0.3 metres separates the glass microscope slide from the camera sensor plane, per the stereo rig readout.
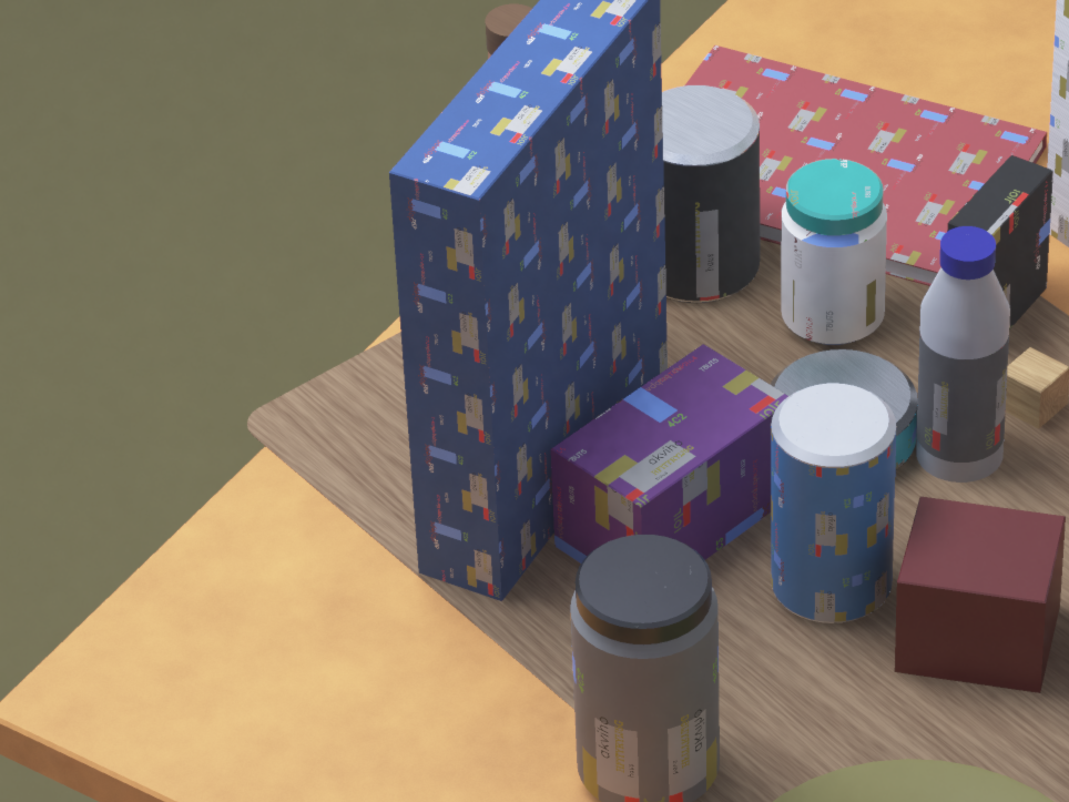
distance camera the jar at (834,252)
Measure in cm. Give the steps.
Physical size: about 5.9 cm
Opposite edges: (782, 251), (885, 251)
Size in pixels = 885 - 782 = 103 px
Focal length: about 4380 px
Distance from the camera = focal length * physical size / size in pixels = 4380 * 5.9 / 103 = 250.9 cm
